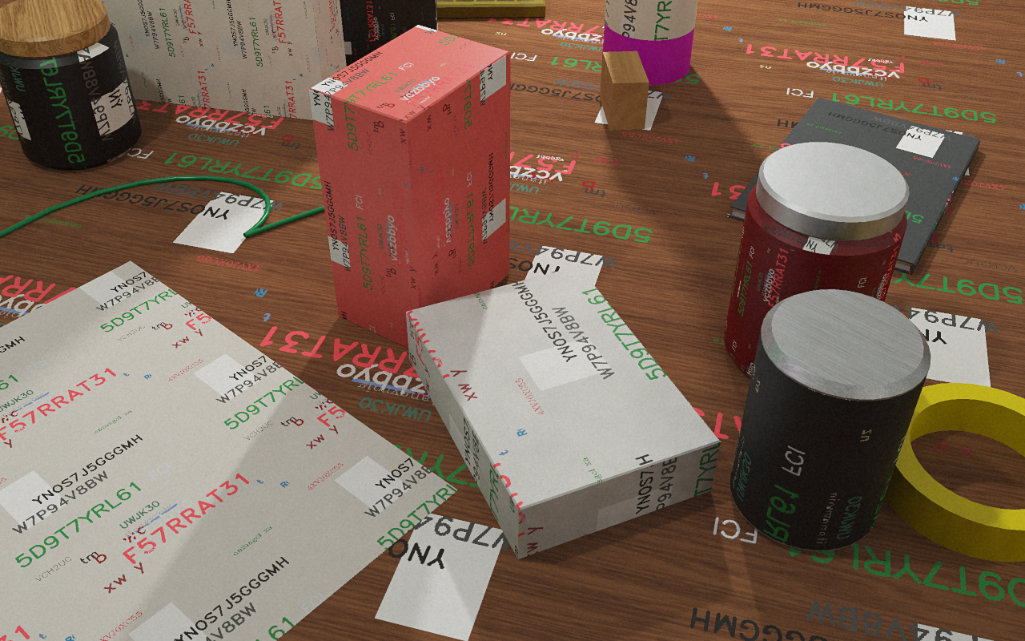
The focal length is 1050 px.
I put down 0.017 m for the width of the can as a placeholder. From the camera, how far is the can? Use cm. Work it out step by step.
Actual size ≈ 7.1 cm
Endpoints: (748, 394), (902, 445)
Size in the image = √((902 - 748)² + (445 - 394)²) = 162 px
Depth = focal length × actual size / size in the image = 1050 × 7.1 / 162 = 46.0 cm
